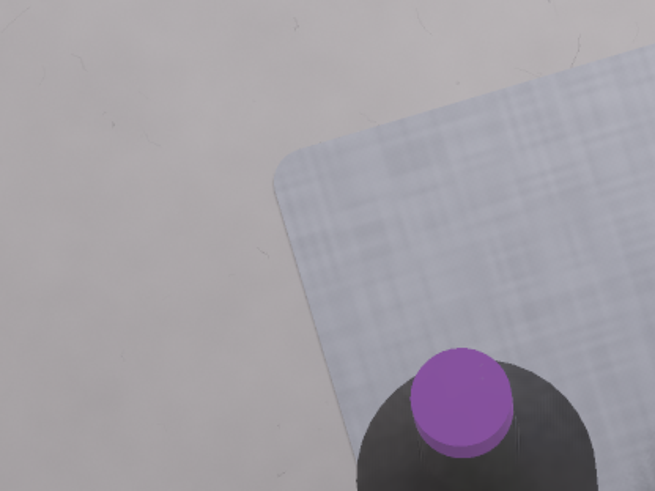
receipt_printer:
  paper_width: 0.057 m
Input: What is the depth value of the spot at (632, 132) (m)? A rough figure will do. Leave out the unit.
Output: 2.1
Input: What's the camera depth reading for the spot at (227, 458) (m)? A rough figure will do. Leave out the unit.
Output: 2
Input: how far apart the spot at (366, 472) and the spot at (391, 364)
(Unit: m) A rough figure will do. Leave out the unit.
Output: 0.2
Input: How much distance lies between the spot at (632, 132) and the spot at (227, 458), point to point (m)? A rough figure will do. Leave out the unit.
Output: 0.2
